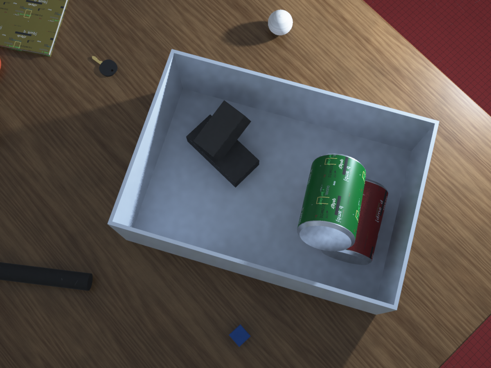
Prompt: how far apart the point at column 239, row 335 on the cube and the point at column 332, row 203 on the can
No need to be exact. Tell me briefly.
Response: roughly 9in

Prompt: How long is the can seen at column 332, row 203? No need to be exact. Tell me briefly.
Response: Roughly 5in.

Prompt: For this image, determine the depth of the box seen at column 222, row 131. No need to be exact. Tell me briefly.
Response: The camera is 33in from the box seen at column 222, row 131.

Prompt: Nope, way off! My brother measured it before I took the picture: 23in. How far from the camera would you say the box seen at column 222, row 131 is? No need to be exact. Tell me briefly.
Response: I'll go with the given 23in.

